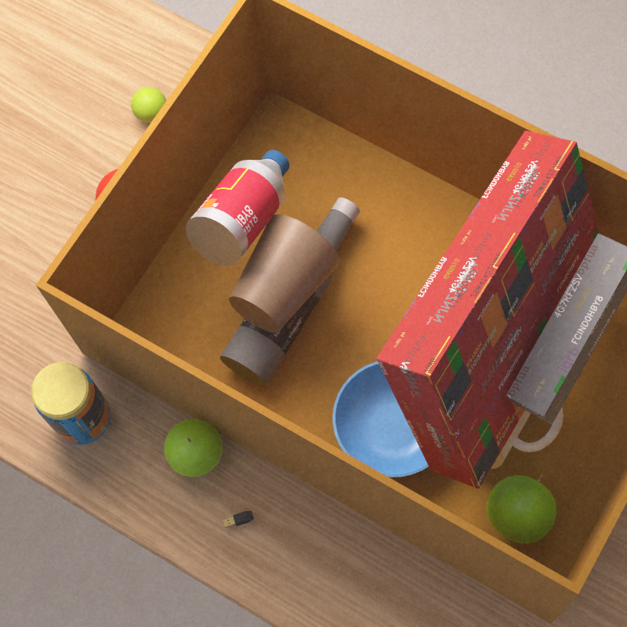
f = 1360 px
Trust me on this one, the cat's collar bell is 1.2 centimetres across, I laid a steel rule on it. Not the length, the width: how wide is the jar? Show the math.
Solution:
Depth ≈ 141.5 cm
Edge pixels: (49, 423), (93, 382)
Span in the image = sqrt((93 - 49)^2 + (423 - 382)^2) = 60 px
Real span = depth * span in the image / focal length = 141.5 * 60 / 1360 = 6.2 cm
